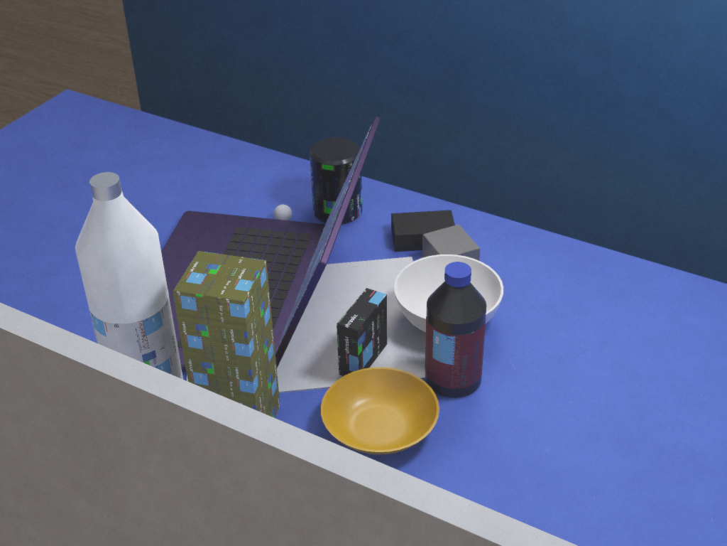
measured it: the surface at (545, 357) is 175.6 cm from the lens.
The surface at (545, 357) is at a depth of 175.6 cm.
